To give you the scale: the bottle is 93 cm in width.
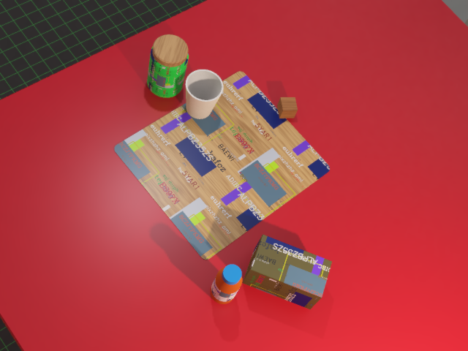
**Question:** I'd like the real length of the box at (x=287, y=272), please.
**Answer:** 12.8 cm

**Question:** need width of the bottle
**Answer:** I think there's been a mix-up: it looks like 4.1 cm, not 93 cm.

